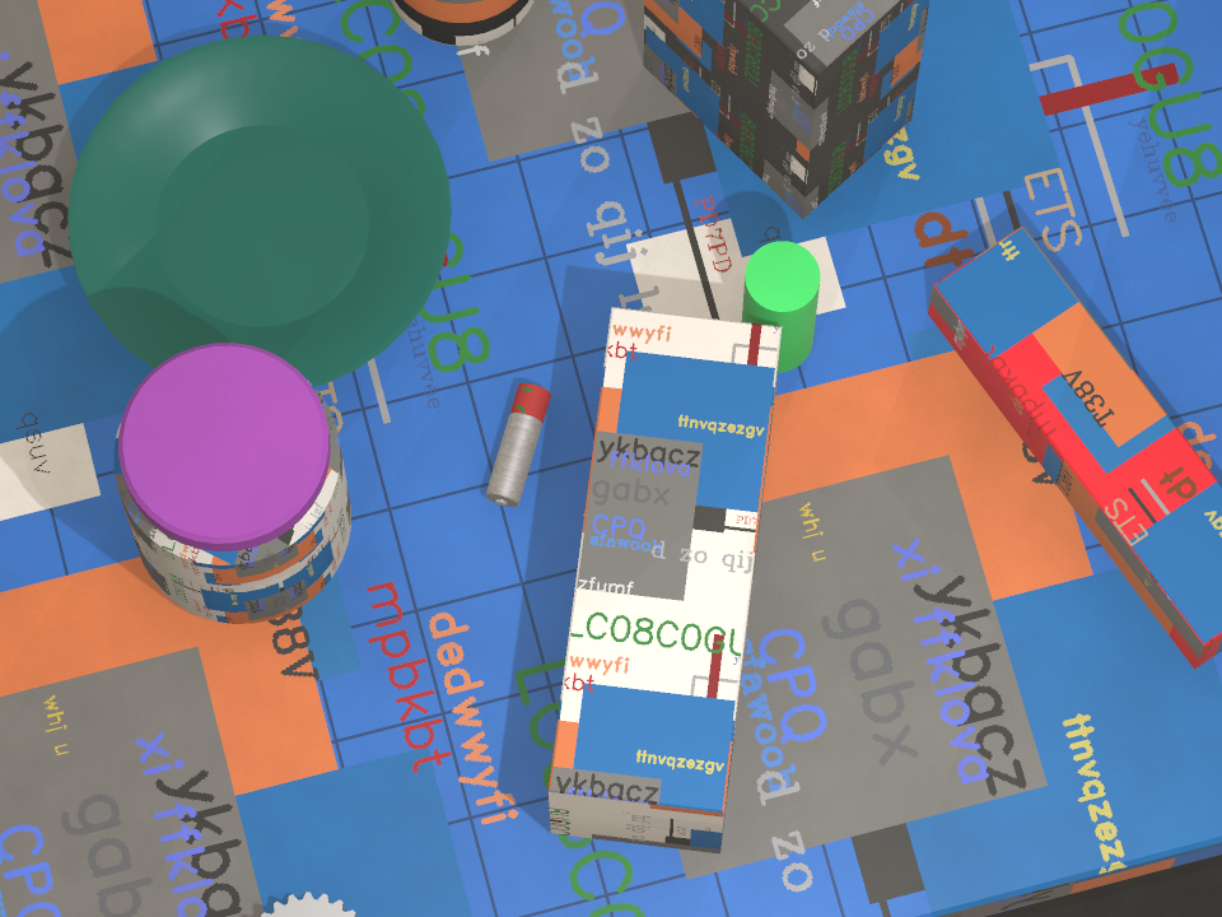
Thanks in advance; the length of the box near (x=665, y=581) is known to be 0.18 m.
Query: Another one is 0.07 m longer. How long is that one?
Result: 0.25 m
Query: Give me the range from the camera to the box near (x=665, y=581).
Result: 1.67 m
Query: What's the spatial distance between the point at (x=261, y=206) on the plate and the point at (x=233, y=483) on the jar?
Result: 0.16 m
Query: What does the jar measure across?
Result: 0.07 m
